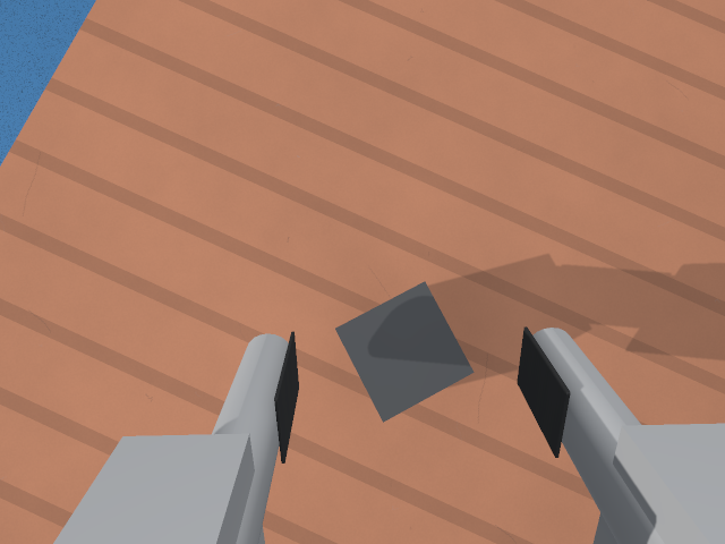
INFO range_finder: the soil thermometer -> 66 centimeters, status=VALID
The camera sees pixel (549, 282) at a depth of 20.1 centimeters.
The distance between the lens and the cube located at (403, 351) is 16 centimeters.
